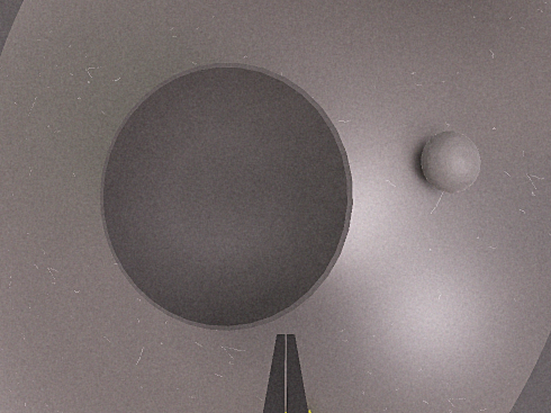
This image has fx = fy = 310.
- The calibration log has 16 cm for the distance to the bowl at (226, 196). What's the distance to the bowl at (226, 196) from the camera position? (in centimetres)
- 16 cm
